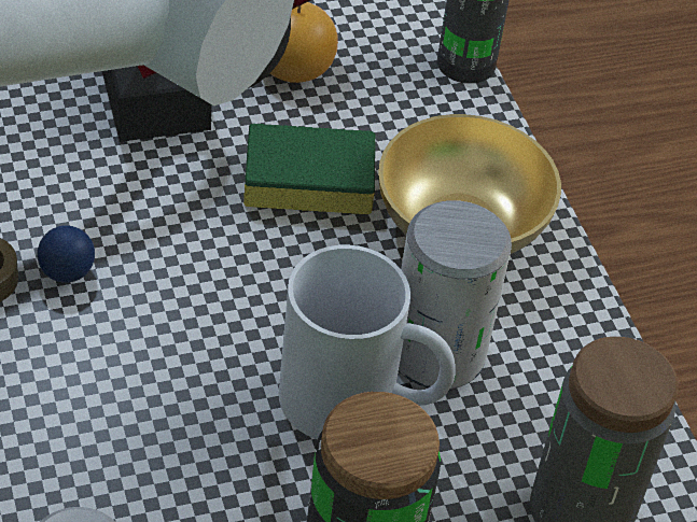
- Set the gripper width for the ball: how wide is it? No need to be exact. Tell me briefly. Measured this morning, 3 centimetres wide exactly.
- 3 centimetres wide.
